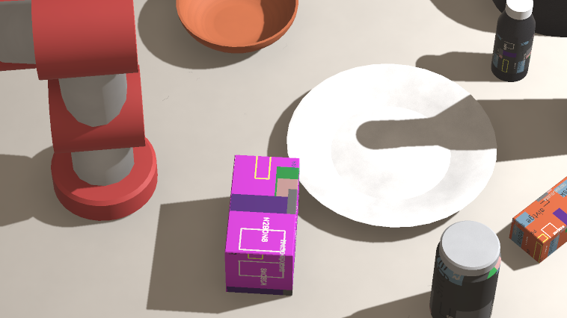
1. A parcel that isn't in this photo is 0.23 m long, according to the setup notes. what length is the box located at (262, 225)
Roughly 0.15 m at its longest.
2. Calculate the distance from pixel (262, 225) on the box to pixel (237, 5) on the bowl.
My estimate is 0.39 m.
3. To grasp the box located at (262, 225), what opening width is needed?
Around 0.07 m, I'd say.
